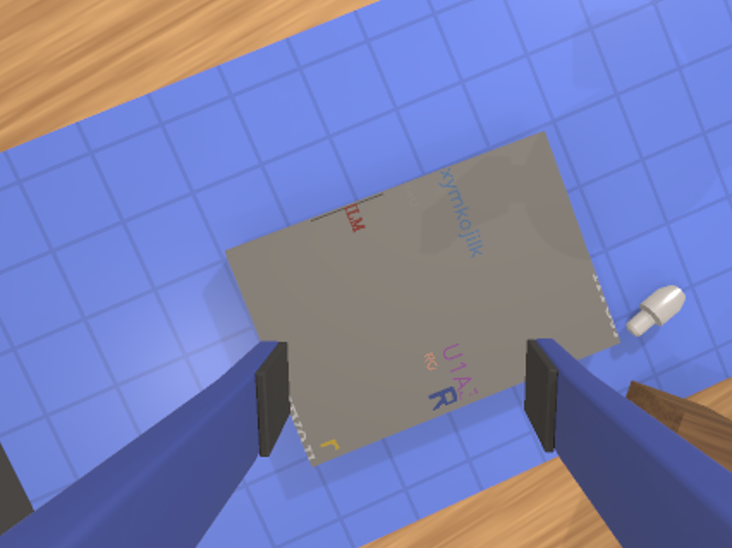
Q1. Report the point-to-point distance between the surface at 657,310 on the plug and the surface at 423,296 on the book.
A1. It's about 12.5 cm.

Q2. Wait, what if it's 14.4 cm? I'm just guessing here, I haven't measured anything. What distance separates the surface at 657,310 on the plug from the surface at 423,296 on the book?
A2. roughly 12.5 cm

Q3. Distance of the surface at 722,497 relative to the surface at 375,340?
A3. Roughly 18.8 cm.

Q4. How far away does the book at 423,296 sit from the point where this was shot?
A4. 23.7 cm from the camera.

